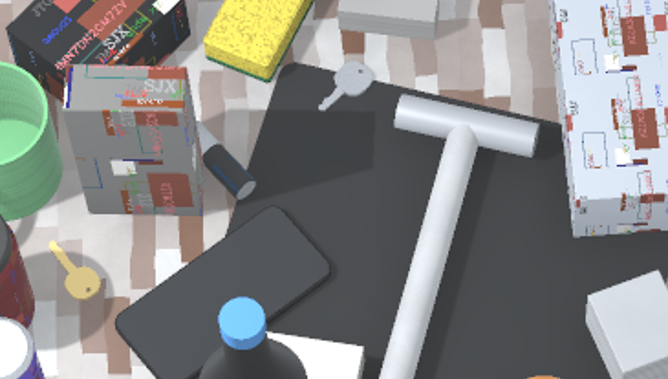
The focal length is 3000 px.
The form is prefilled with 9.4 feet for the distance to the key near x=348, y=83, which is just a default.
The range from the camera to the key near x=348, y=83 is 7.8 feet.
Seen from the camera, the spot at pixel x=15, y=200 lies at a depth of 7.6 feet.
